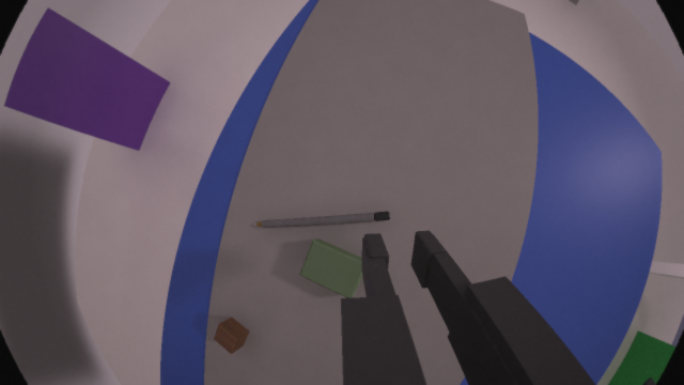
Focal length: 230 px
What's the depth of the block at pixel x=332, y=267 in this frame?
17.6 centimetres
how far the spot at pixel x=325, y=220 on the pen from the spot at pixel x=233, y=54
183.8 centimetres
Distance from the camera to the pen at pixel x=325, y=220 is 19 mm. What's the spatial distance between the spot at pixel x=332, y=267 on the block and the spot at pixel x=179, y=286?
22.9 centimetres
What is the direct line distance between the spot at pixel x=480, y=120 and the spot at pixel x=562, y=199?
12.1 centimetres
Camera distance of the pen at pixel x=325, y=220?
About 19.2 centimetres, going by the photo. Is 19 mm a typo?
